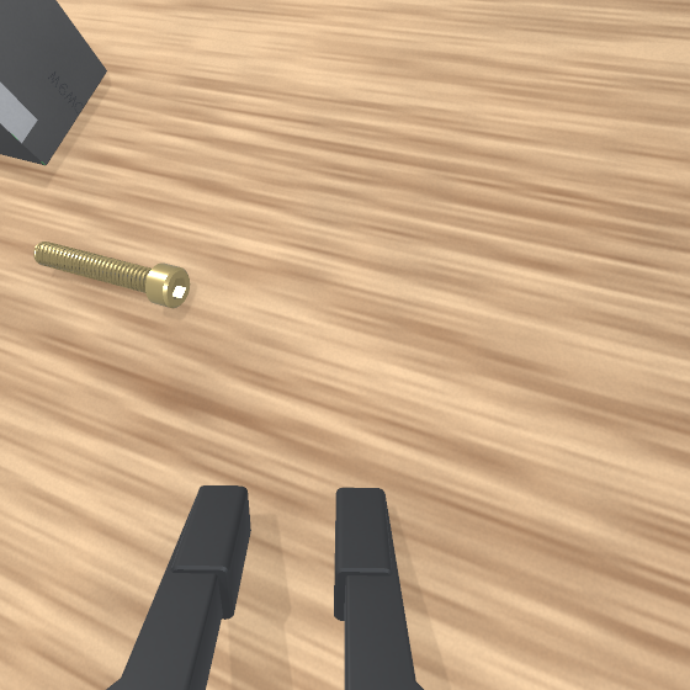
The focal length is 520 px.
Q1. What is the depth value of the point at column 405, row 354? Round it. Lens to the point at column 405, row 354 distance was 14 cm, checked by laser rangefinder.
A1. 14 cm.

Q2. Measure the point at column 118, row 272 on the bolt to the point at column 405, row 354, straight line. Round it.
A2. About 9 cm.

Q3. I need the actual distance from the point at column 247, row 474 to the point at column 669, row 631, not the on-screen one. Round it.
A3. About 10 cm.

